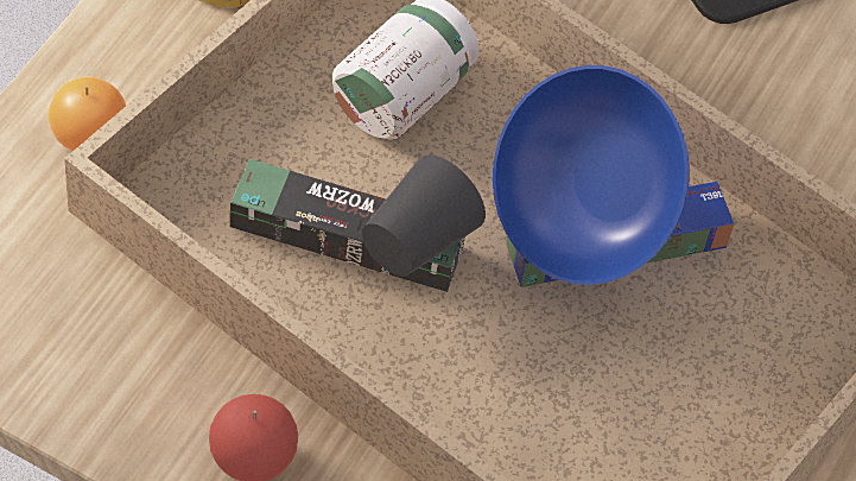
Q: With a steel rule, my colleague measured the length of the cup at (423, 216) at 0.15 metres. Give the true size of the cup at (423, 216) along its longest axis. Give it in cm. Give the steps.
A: True span = 15.0 cm, as given
There's nothing to calculate: the length is 15.0 cm.
